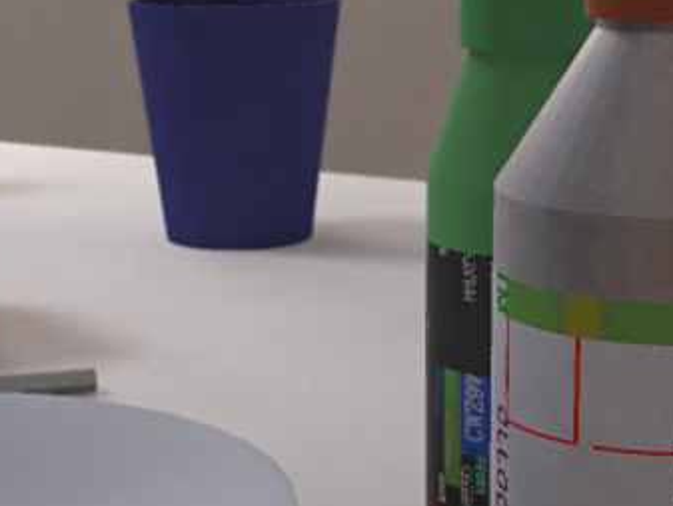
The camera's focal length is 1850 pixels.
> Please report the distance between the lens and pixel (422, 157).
136 inches
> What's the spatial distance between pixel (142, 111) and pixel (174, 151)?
102 inches
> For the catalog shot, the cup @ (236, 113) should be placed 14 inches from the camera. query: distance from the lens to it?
29 inches
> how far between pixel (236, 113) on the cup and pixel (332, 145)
105 inches
